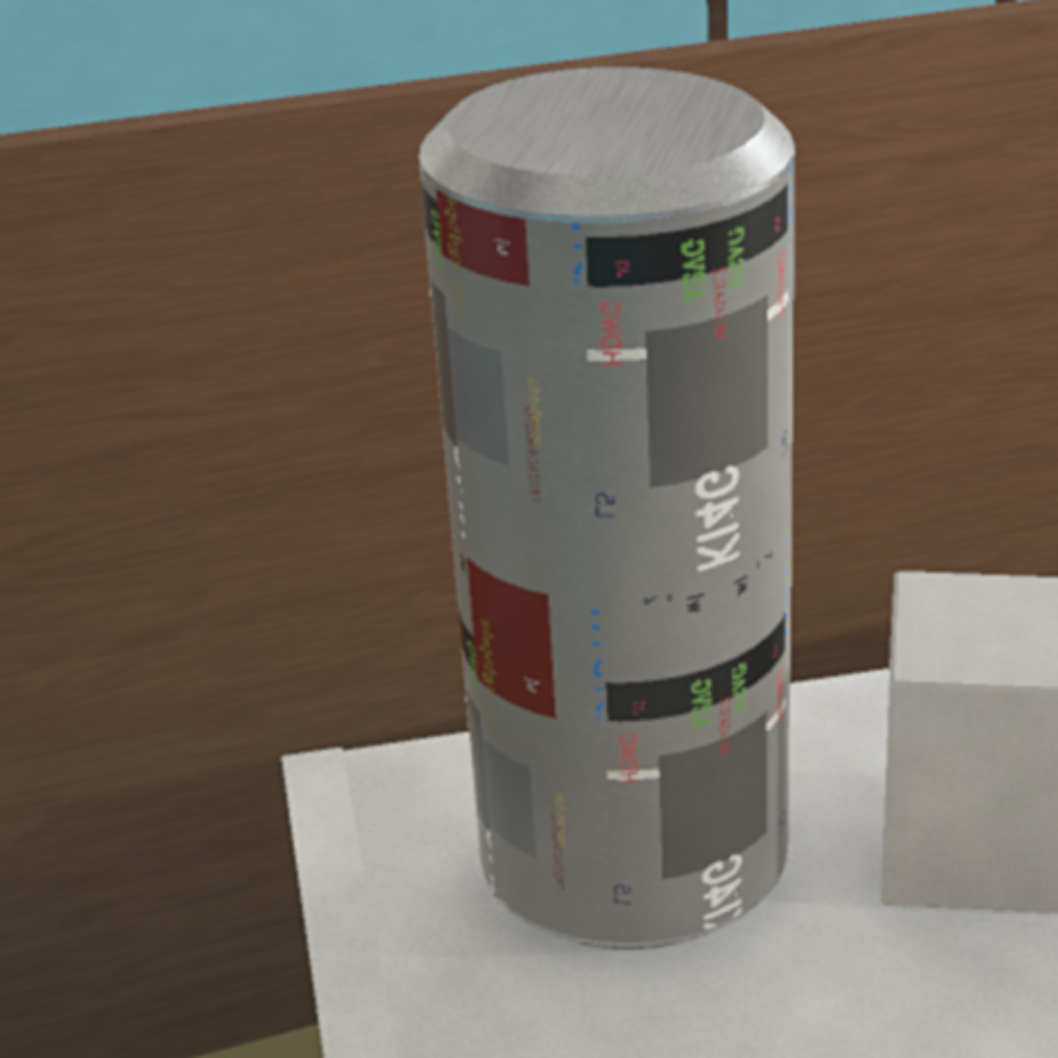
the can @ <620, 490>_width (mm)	51
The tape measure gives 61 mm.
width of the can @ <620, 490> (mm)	61
